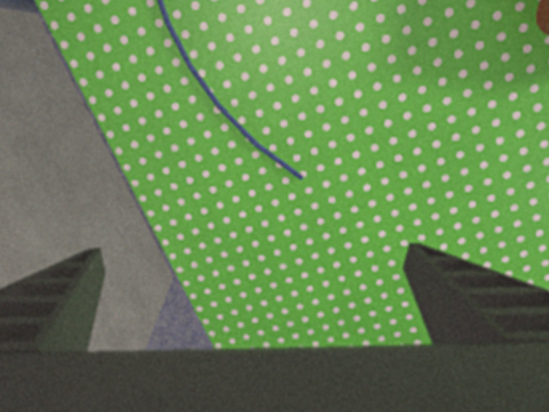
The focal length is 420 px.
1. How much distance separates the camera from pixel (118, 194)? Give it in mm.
Approximately 967 mm
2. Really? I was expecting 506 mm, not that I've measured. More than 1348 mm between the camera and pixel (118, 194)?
No
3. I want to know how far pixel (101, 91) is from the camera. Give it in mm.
Approximately 324 mm
